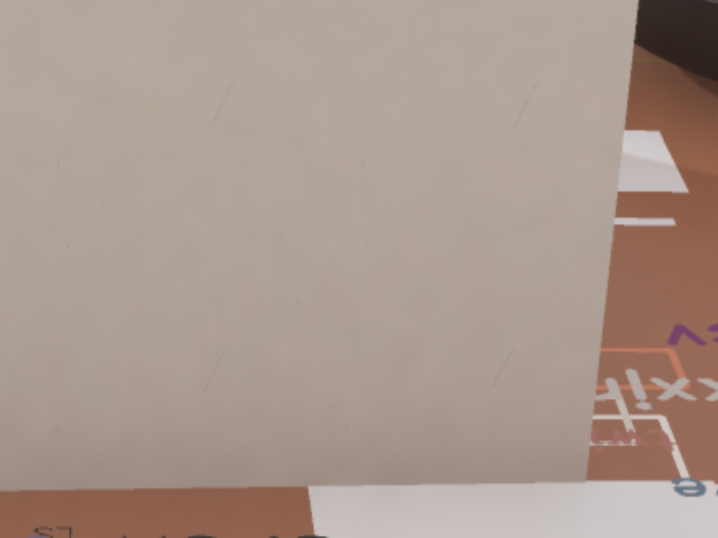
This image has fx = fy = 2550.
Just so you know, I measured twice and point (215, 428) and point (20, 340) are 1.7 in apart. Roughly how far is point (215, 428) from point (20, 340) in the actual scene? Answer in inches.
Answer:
1.7
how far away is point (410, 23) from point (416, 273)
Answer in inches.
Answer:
2.1
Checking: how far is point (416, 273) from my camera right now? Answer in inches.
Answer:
19.6
